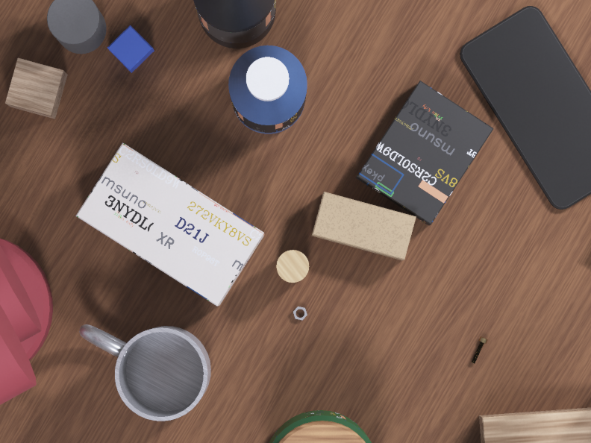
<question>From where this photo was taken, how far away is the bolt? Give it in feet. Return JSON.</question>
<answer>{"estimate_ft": 5.9}</answer>
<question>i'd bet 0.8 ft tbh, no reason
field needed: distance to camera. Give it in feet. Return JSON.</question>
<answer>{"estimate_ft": 5.9}</answer>
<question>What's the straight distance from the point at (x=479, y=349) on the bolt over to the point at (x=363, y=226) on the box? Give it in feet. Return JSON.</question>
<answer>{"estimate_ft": 0.4}</answer>
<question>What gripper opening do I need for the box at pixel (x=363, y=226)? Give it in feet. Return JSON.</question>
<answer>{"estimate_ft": 0.1}</answer>
